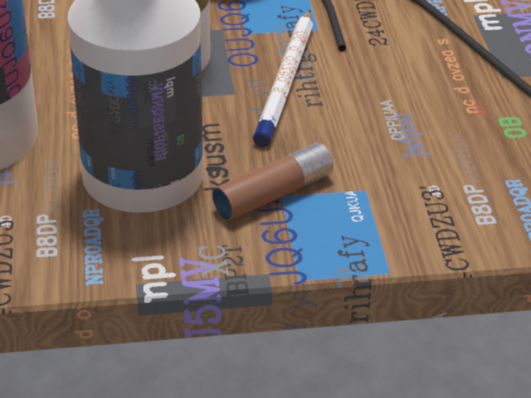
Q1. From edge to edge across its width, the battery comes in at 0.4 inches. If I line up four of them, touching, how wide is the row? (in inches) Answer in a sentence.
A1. That would be 1.6 inches.

